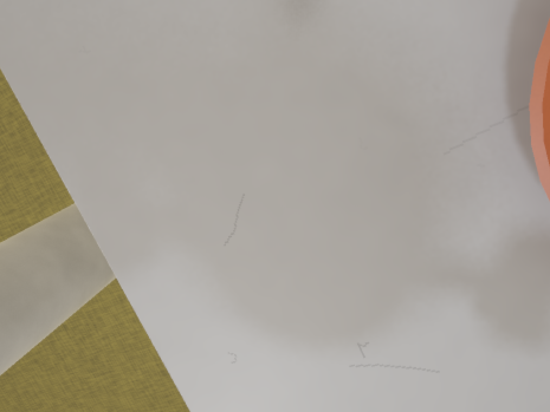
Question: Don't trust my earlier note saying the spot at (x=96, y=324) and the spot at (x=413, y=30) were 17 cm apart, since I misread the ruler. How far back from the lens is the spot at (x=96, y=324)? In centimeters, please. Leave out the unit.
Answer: 118.2

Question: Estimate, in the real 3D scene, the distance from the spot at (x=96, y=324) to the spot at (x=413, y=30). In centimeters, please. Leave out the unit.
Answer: 114

